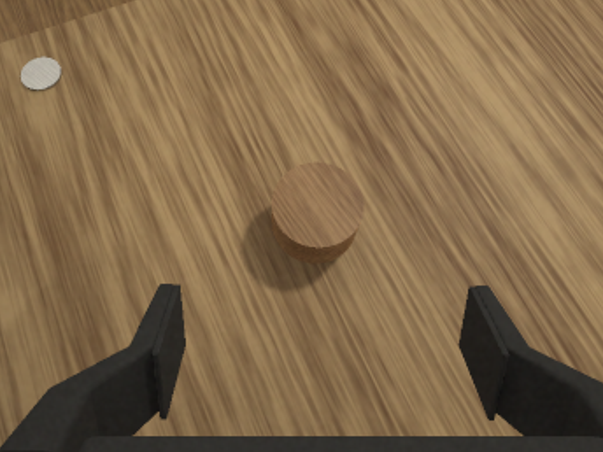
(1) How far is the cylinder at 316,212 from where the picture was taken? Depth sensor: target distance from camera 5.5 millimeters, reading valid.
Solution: Roughly 249 millimeters. The 5.5 millimeters figure must have the wrong number or unit.
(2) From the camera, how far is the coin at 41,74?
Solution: Around 295 millimeters.
